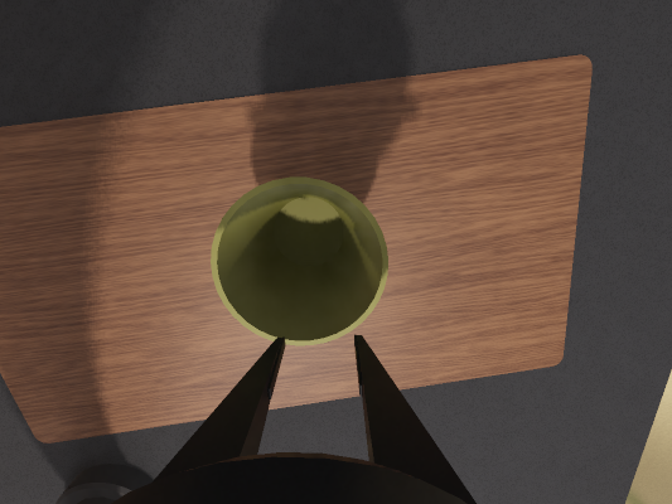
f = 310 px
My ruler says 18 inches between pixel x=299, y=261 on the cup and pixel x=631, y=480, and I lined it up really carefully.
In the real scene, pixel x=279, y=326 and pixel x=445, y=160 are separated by 7 inches, point to point.
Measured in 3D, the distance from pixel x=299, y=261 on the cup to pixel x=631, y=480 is 18 inches.
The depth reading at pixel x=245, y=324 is 6 inches.
